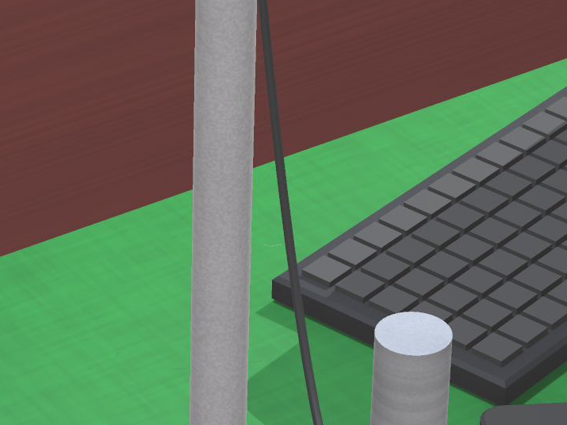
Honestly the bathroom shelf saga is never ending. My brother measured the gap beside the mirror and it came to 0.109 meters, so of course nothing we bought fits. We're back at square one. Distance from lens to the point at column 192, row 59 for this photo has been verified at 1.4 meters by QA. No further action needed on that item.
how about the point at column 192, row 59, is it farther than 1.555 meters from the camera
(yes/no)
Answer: no
